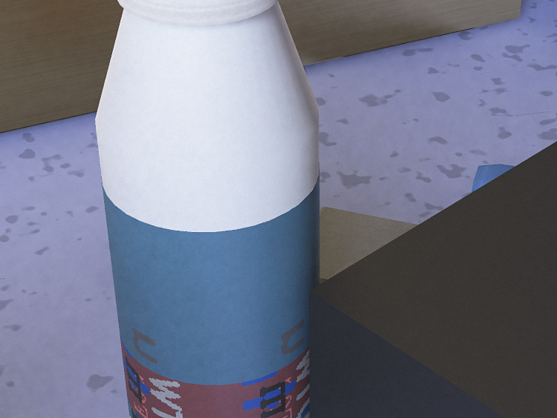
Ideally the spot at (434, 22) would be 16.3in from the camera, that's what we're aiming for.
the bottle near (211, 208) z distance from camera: 8.8in.
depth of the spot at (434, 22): 17.5in.
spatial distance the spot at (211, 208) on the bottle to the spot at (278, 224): 0.6in.
